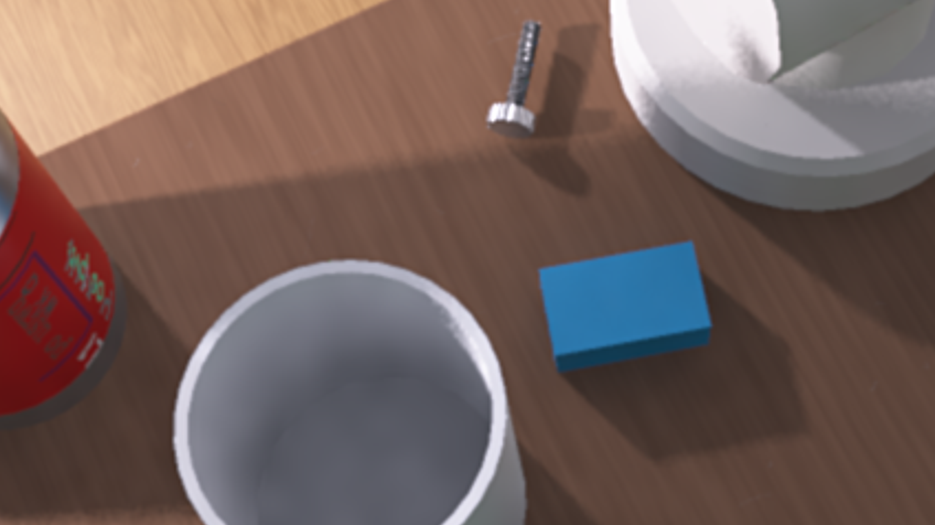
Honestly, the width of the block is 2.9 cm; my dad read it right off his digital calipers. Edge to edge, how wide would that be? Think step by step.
Physical span = 2.9 cm (from the question)
Answer: 2.9 cm
